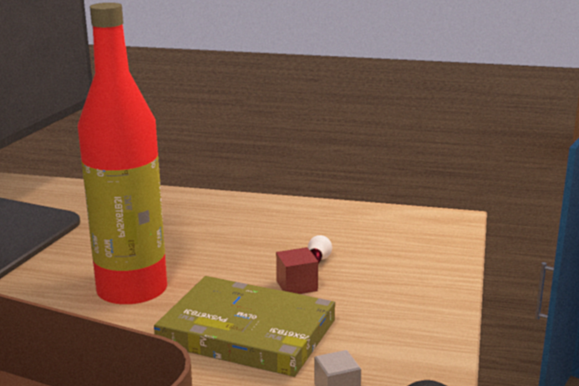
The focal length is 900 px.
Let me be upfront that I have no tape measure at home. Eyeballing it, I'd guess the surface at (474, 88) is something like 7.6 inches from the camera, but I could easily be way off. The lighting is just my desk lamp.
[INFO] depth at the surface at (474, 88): 190.6 inches.
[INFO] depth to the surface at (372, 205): 45.7 inches.
